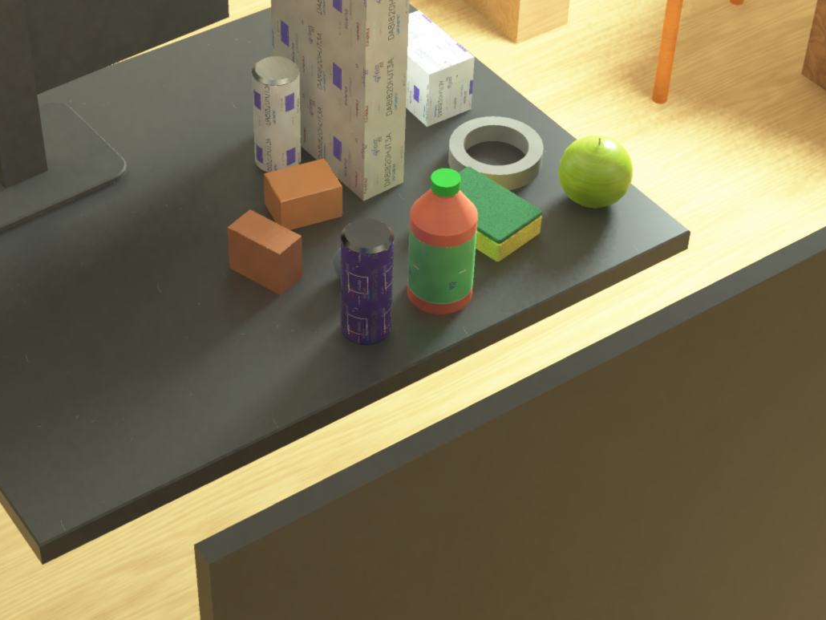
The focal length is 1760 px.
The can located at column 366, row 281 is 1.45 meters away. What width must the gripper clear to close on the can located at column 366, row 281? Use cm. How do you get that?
Distance from the camera = 145.0 cm (as stated)
Edges: (341, 281), (392, 281)
Apparent size = 392 − 341 = 51 px
True size = distance from the camera × apparent size / focal length = 145.0 × 51 / 1760 = 4.2 cm
